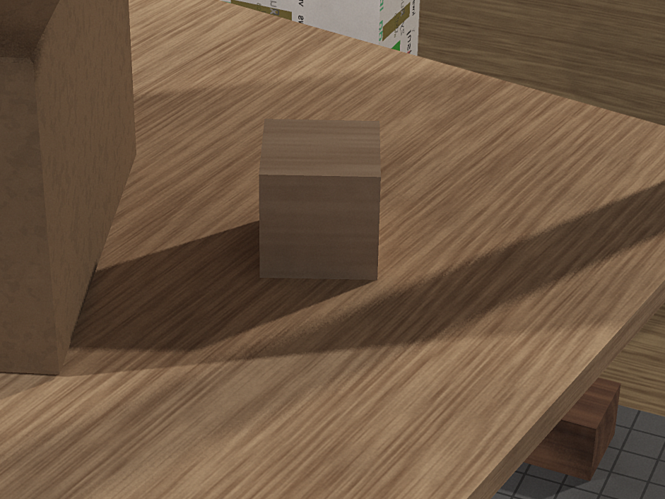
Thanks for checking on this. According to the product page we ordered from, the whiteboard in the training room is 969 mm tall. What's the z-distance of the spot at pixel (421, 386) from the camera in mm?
397

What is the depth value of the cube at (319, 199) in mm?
423

